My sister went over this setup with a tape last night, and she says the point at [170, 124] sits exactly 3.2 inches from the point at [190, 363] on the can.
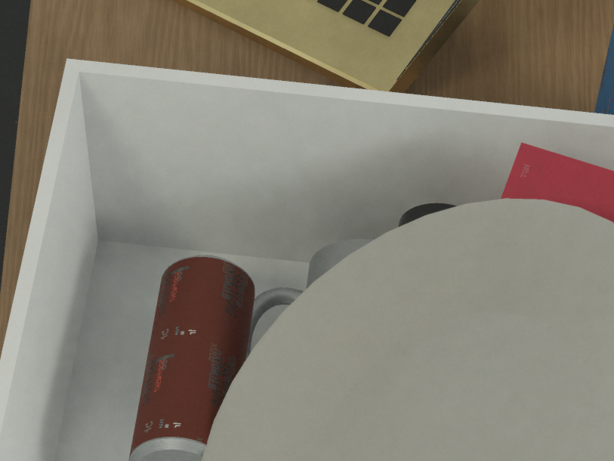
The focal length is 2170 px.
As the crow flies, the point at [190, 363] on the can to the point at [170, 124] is 3.2 inches.
